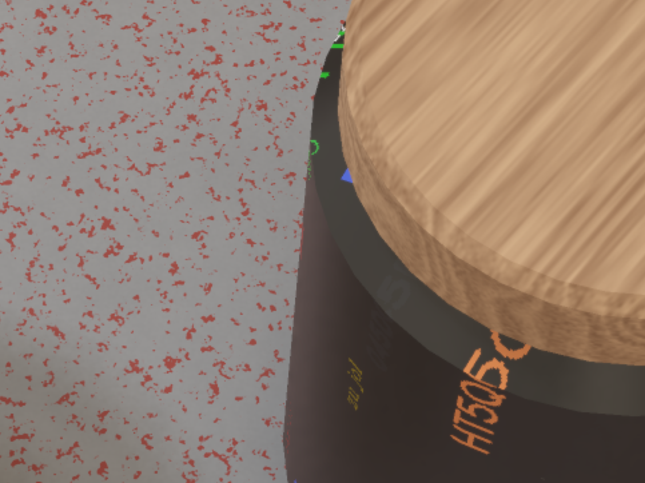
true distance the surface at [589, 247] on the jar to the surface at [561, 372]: 0.019 meters.
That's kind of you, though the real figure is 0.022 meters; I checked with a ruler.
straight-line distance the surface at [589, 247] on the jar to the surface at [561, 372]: 0.022 meters.
